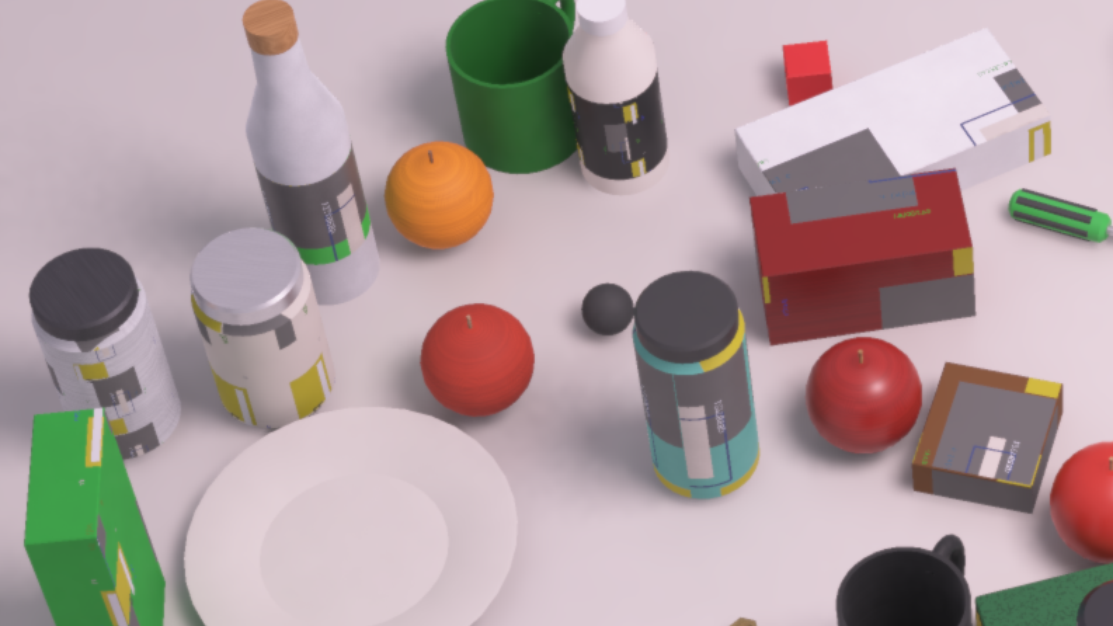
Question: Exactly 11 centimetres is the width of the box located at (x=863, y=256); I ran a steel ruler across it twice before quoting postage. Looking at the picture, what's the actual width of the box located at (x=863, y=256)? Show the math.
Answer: True size = 11.0 cm (given)
There's nothing to calculate: the width is 11.0 cm.
